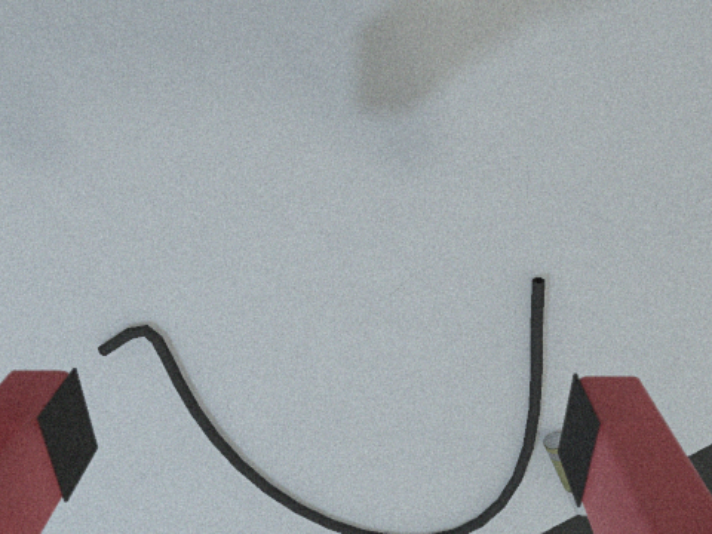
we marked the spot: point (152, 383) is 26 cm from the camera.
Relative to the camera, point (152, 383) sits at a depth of 26 cm.
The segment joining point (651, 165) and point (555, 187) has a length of 3.4 cm.
